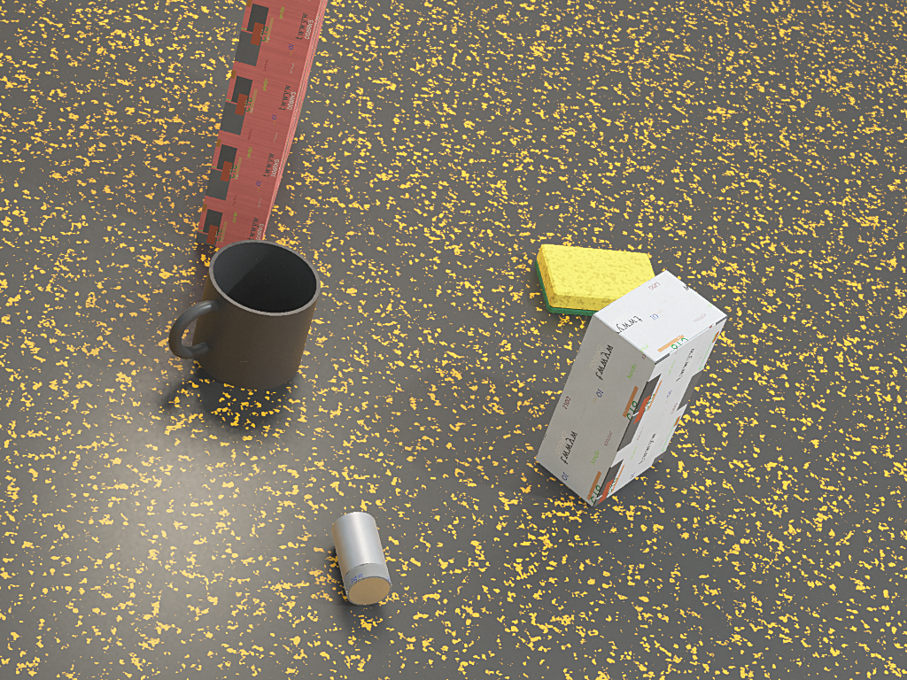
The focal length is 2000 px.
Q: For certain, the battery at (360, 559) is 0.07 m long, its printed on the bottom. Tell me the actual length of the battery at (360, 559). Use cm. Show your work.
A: Physical span = 7.0 cm (your figure)
No estimate is needed, so the answer is 7.0 cm.
